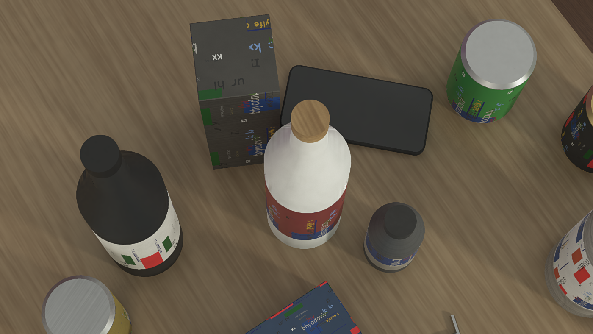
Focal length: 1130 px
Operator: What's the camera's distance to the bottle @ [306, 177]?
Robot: Roughly 0.944 m from the viewpoint.
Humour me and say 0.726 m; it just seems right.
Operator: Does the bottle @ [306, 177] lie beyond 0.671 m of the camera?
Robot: yes
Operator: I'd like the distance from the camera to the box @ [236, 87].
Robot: Maybe 0.973 m.
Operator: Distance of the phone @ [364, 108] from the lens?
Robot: Close to 1.184 m.
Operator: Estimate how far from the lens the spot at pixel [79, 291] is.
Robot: Its depth is about 1.011 m.
